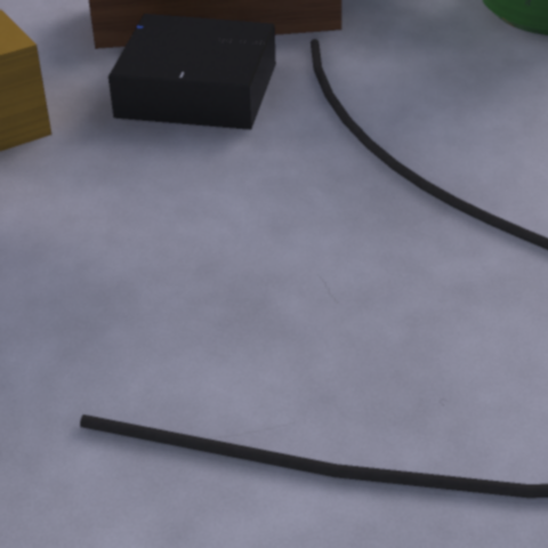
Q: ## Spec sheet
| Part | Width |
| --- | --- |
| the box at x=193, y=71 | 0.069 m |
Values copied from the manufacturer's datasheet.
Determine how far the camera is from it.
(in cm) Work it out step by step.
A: Actual size = 6.9 cm (given)
Opposite edges: (114, 65), (271, 77)
Apparent size = sqrt((271 - 114)^2 + (77 - 65)^2) = 157 px
Focal length: about 1240 px
Depth = focal length * actual size / apparent size = 1240 * 6.9 / 157 = 54.5 cm
